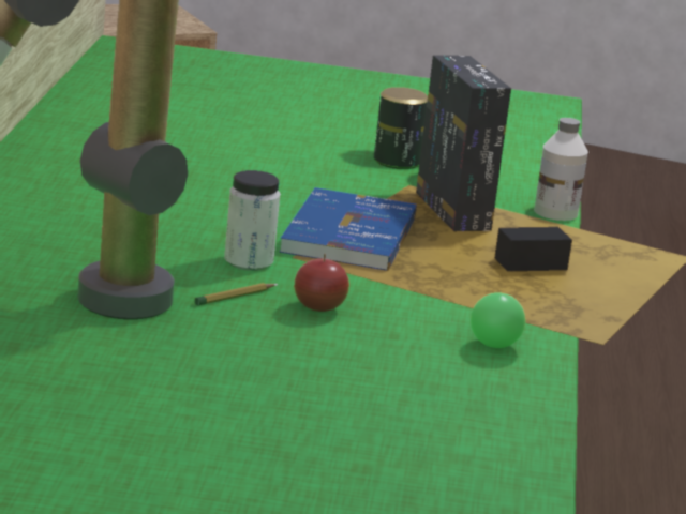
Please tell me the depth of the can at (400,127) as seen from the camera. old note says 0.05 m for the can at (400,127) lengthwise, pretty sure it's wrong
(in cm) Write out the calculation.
Actual size: about 12.4 cm
Edge pixels: (395, 168), (404, 87)
Apparent size = sqrt((404 - 395)^2 + (168 - 87)^2) = 81 px
Focal length: about 1940 px
Distance from the camera = focal length * actual size / apparent size = 1940 * 12.4 / 81 = 297.0 cm
